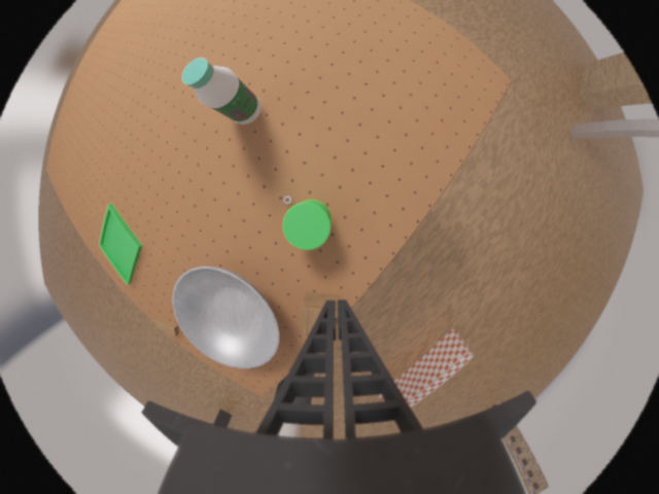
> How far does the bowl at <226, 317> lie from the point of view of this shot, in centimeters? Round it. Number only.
34
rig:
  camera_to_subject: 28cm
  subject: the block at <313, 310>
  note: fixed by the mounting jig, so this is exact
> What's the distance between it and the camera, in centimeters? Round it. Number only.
28
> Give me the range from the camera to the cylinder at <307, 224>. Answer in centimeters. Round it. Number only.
24
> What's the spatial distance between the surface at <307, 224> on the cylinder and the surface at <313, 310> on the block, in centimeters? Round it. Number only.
11
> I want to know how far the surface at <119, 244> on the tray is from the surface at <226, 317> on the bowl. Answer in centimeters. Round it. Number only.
30
